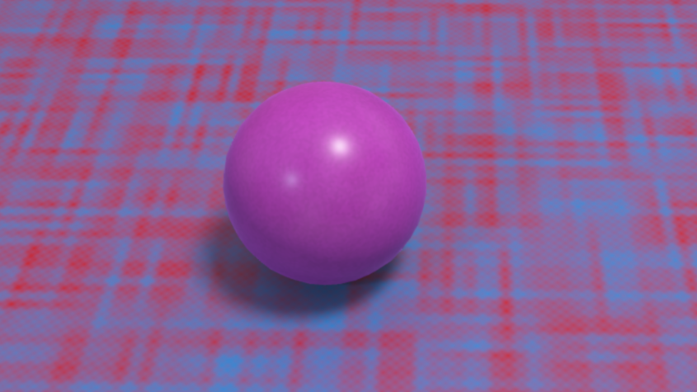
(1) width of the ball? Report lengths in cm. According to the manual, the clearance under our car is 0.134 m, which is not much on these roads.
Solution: 3.8 centimetres
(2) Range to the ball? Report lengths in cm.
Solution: 21 centimetres
